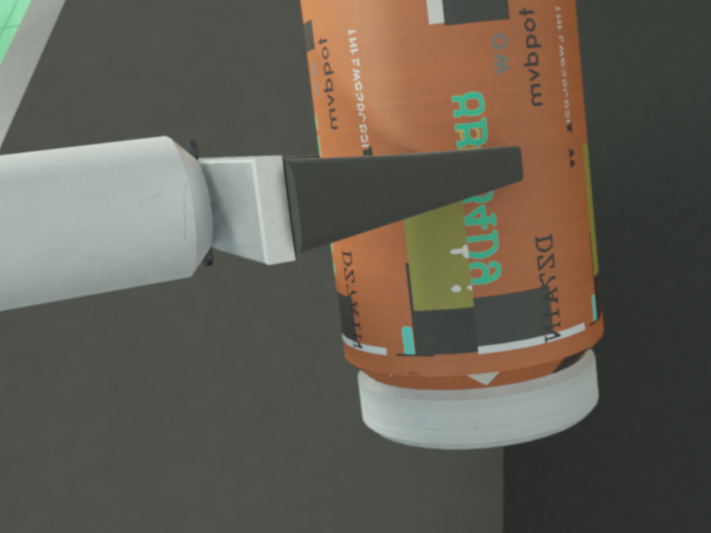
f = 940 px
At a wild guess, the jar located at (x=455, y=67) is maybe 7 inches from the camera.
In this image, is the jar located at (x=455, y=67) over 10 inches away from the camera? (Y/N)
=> N.
